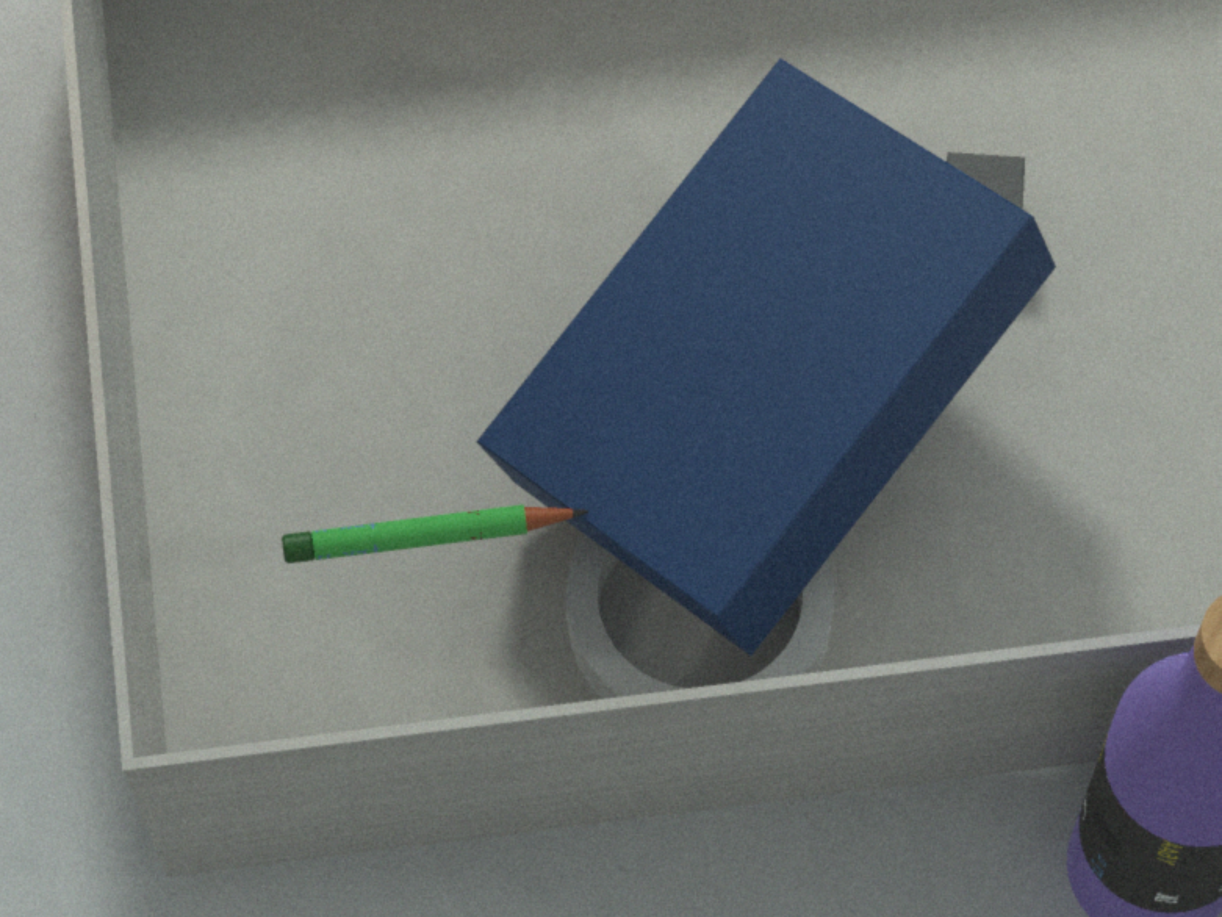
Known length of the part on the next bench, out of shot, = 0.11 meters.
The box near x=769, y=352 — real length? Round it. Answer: 0.2 meters
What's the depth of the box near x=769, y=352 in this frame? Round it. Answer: 1.2 meters
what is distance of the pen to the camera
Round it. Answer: 1.2 meters
